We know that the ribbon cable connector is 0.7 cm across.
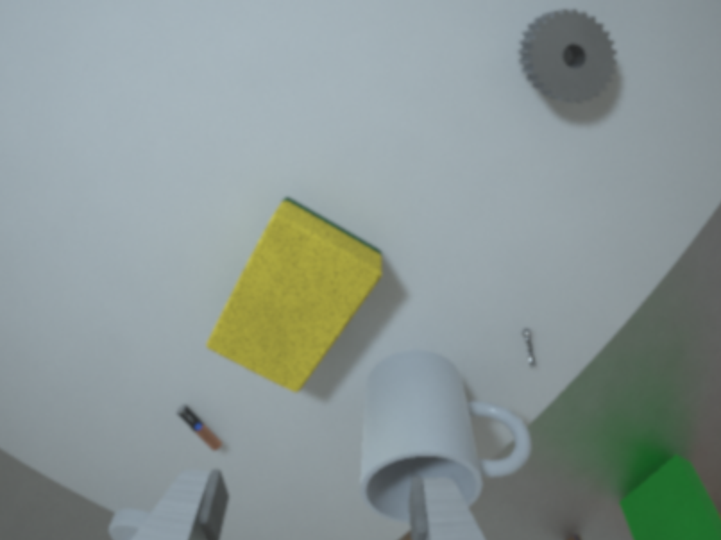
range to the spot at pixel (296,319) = 25.1 cm.
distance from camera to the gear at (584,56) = 19.4 cm.
